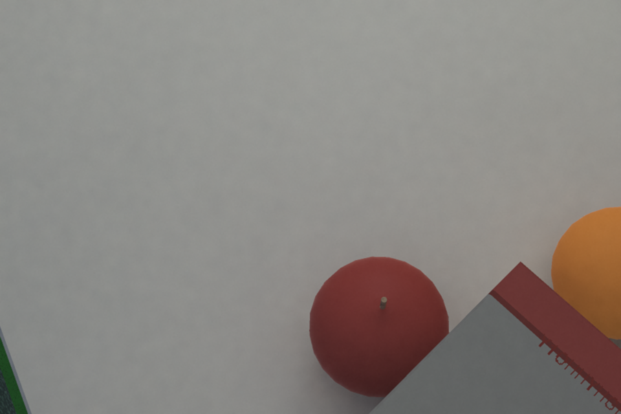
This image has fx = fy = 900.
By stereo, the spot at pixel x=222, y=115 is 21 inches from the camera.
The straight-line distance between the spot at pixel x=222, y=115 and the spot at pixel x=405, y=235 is 5 inches.
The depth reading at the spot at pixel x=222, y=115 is 21 inches.
